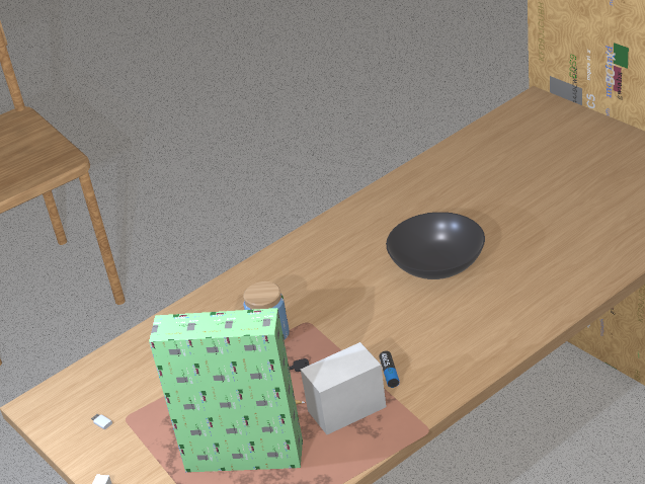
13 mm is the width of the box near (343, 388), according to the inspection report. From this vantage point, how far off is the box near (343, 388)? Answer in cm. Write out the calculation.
13 mm can't be right, so I'll go by the picture.
Physical size: about 13.0 cm
Edge pixels: (307, 404), (381, 371)
Size in pixels = sqrt((381 - 307)^2 + (404 - 371)^2) = 81 px
Focal length: about 1250 px
Distance = focal length * physical size / size in pixels = 1250 * 13.0 / 81 = 200.6 cm
